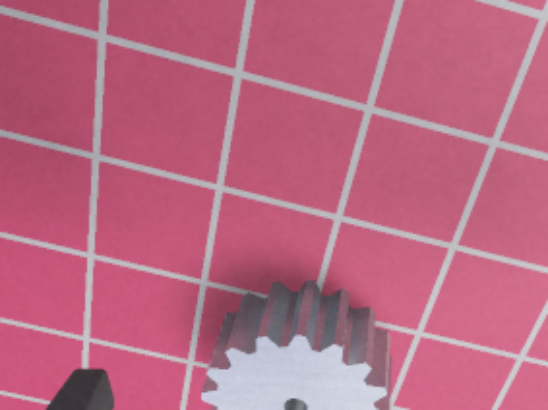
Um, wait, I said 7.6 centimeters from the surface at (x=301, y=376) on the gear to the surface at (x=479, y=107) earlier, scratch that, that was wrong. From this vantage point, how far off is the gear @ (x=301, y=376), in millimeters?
170 mm
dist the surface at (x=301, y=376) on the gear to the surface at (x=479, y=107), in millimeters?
70 mm
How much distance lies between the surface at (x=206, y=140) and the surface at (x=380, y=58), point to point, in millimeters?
41 mm
